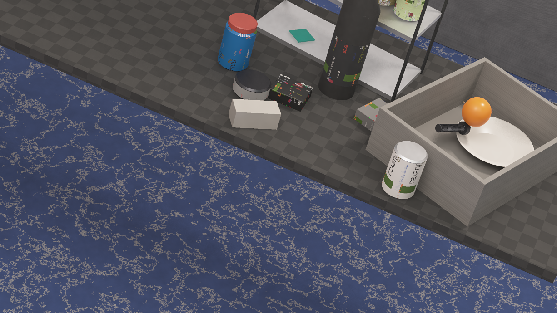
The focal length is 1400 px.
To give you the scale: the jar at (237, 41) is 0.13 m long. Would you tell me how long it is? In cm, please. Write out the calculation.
Actual span ~ 13.0 cm (from the question)
There's nothing to calculate: the length is 13.0 cm.
